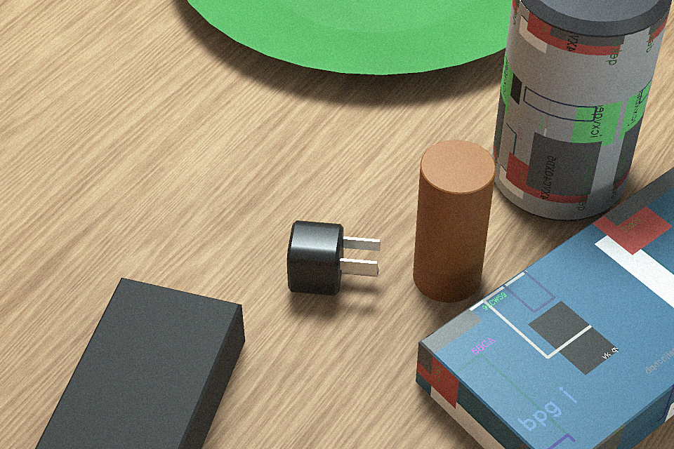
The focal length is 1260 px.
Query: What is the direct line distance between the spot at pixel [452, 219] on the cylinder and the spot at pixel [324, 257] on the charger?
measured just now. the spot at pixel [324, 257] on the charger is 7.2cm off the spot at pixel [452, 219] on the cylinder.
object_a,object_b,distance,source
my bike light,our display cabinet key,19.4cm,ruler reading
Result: 7.2cm
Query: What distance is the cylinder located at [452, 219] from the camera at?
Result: 62cm
